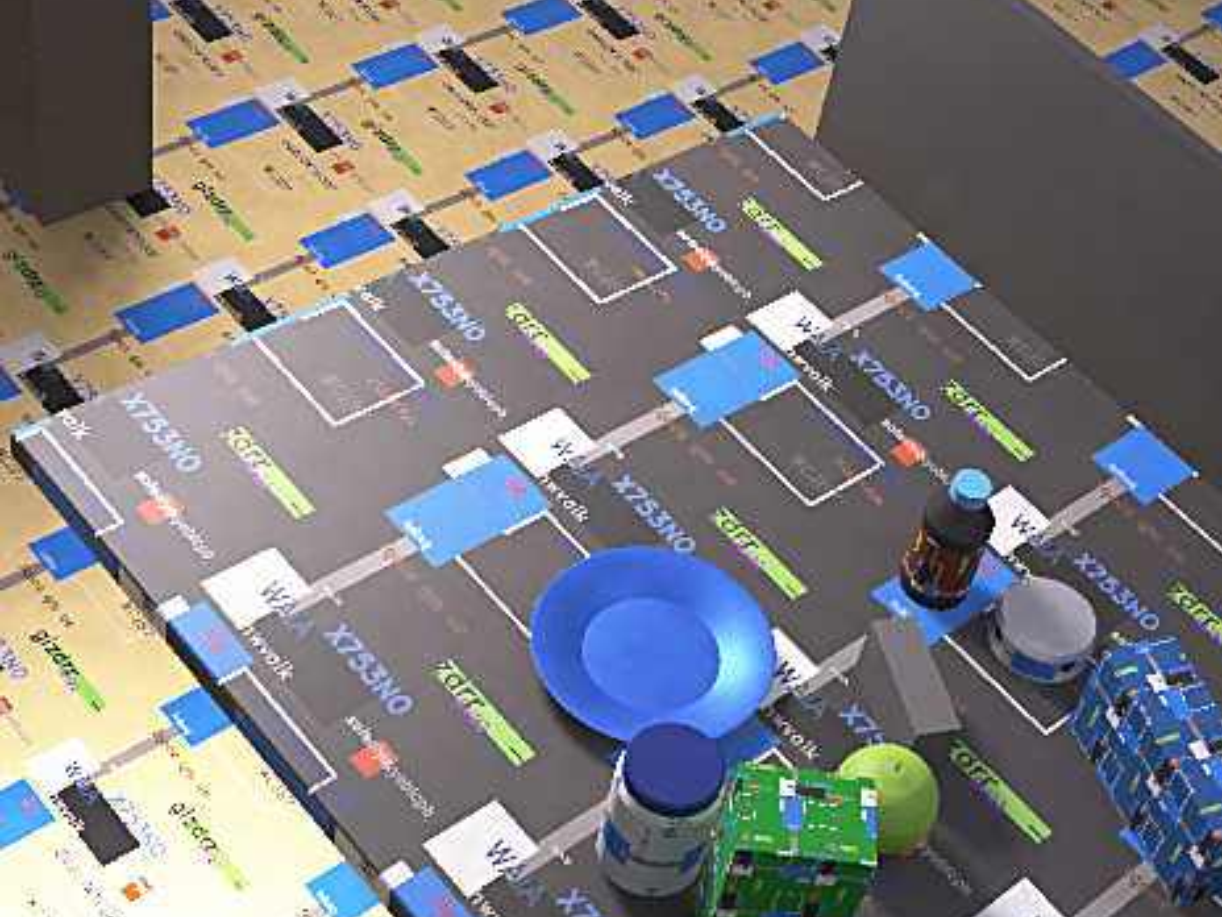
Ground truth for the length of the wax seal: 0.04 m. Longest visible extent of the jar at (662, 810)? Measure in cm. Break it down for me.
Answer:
Depth ≈ 148.9 cm
Opposite edges: (640, 894), (684, 726)
Span in the image = √((684 - 640)² + (894 - 726)²) = 174 px
Focal length ≈ 2190 px
True span = depth · span in the image / focal length = 148.9 · 174 / 2190 = 11.8 cm
